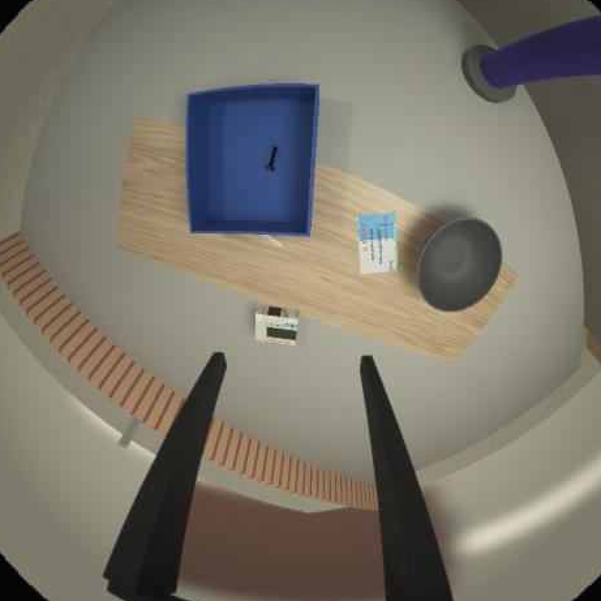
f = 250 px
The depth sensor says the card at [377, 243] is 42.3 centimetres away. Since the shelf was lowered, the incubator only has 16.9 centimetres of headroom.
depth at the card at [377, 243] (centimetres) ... 42.3
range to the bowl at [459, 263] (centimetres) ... 42.3
